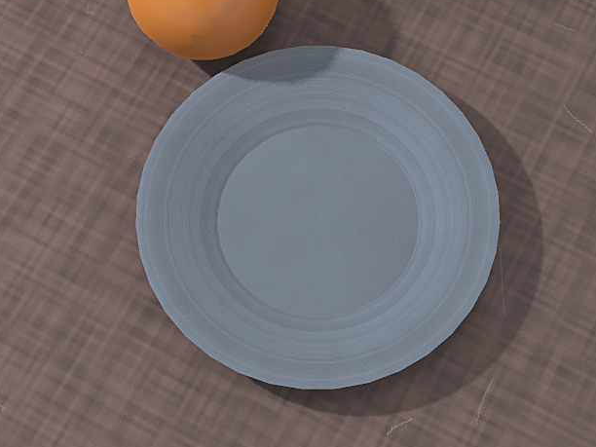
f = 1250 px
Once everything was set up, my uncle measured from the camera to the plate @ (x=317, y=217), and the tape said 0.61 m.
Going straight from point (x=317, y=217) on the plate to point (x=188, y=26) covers 0.11 m.
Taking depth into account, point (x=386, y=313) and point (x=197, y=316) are 0.09 m apart.
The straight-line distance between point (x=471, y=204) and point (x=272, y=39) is 0.14 m.
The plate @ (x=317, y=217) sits 0.61 m from the camera.
